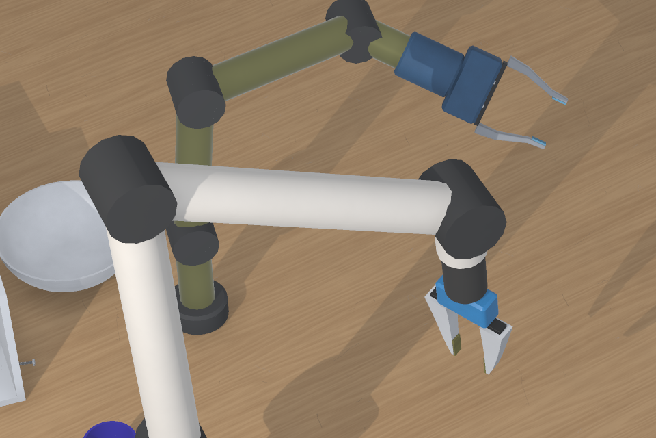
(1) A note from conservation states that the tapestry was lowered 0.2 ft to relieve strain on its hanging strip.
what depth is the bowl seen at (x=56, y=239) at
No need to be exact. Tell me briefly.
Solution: The depth of the bowl seen at (x=56, y=239) is 10 ft.
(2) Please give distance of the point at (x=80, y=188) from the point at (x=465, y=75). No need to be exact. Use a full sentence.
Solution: A straight line from the point at (x=80, y=188) to the point at (x=465, y=75) would be 2 ft long.
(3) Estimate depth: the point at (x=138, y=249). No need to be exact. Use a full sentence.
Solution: The distance between the lens and the point at (x=138, y=249) is 7 ft.
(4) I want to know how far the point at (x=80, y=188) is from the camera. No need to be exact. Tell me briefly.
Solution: The point at (x=80, y=188) is at a depth of 10 ft.
